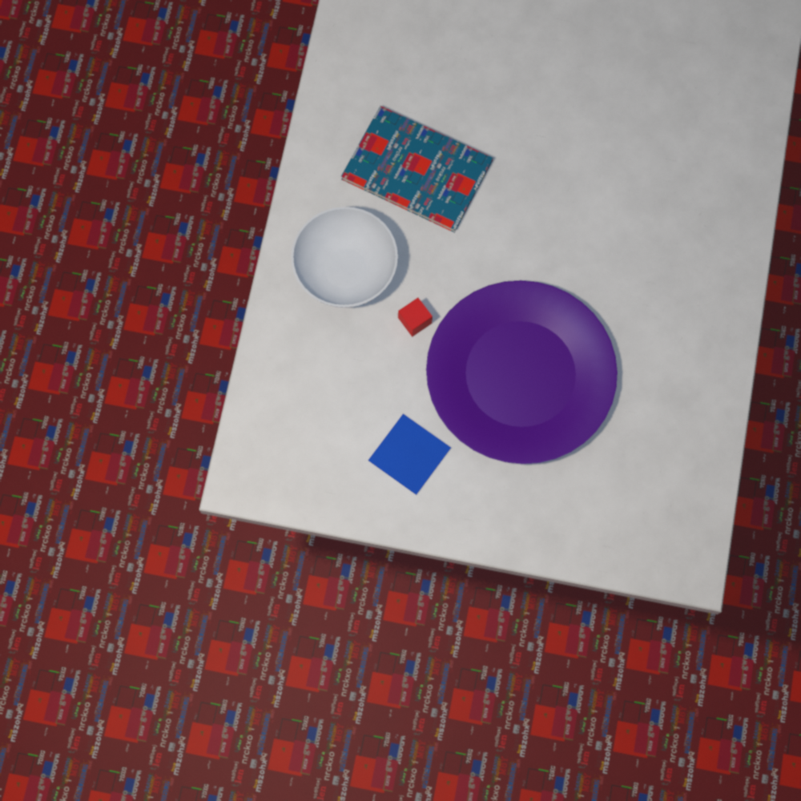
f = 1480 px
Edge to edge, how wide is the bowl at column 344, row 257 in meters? 0.15 meters
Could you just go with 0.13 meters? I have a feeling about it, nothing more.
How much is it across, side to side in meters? 0.15 meters
